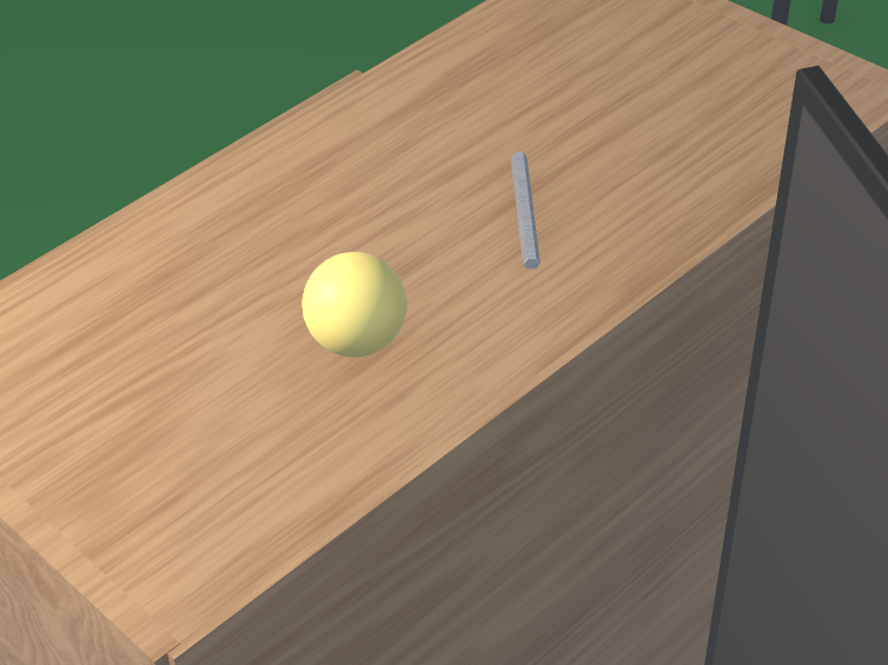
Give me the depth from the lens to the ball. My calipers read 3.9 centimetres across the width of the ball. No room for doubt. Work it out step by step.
Actual span ≈ 3.9 cm (given)
Opposite edges: (303, 304), (406, 304)
Span in pixels = 406 − 303 = 103 px
Focal length ≈ 1610 px
Depth = focal length × actual span / span in pixels = 1610 × 3.9 / 103 = 61.0 cm
